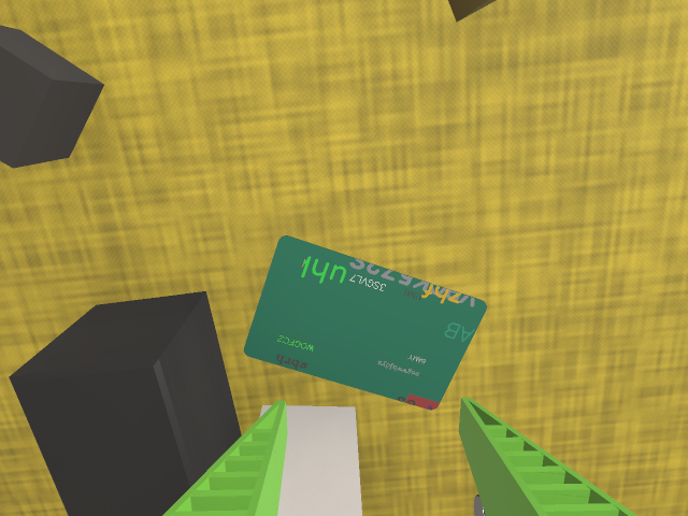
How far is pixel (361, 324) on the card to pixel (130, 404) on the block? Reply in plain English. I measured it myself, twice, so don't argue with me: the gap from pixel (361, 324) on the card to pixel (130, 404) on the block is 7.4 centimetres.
Measured point to point, pixel (361, 324) on the card and pixel (130, 404) on the block are 7.4 centimetres apart.
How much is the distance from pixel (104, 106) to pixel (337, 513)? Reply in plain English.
The distance from pixel (104, 106) to pixel (337, 513) is 13.2 centimetres.
